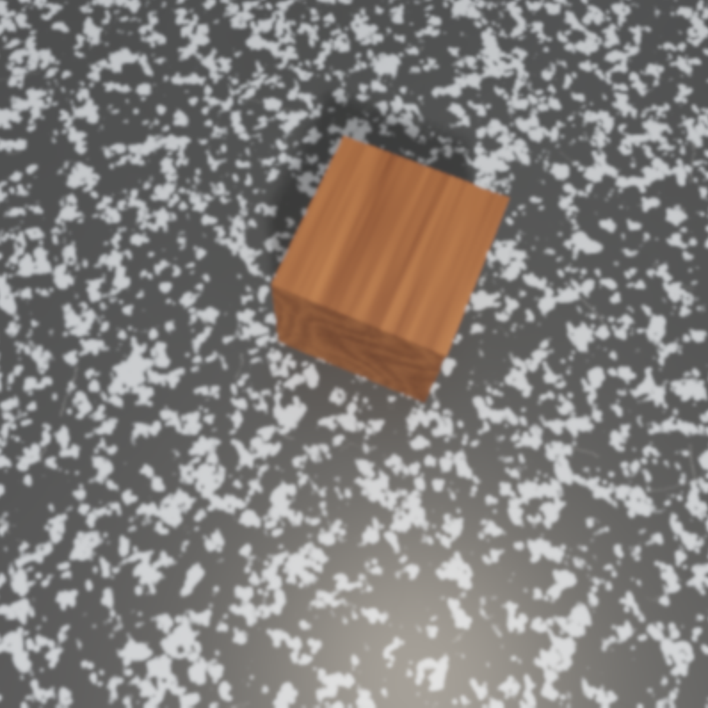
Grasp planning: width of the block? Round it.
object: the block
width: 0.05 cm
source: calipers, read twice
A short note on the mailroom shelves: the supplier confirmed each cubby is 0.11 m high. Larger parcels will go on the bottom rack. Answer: I think there's been a mix-up: it looks like 0.05 m, not 0.05 cm.
